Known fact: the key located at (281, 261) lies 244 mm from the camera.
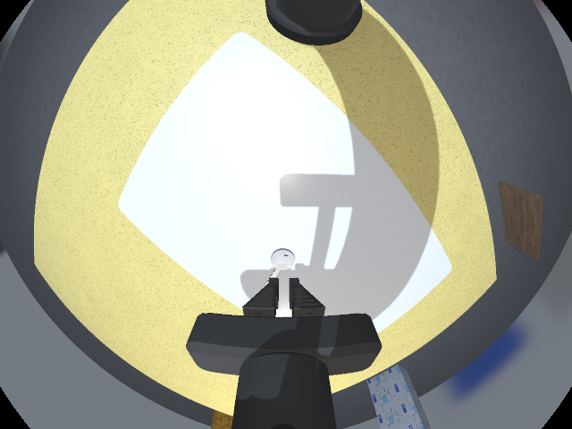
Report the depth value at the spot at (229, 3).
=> 143 mm
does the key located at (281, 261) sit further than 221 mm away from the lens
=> yes
